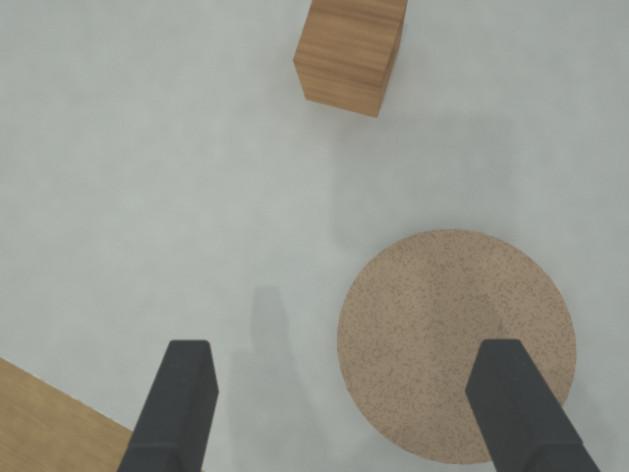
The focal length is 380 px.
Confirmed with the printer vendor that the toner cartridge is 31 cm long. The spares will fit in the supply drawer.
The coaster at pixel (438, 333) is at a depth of 15.7 cm.
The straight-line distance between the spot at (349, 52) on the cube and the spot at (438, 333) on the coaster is 11.5 cm.
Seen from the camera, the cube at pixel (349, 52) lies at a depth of 14 cm.
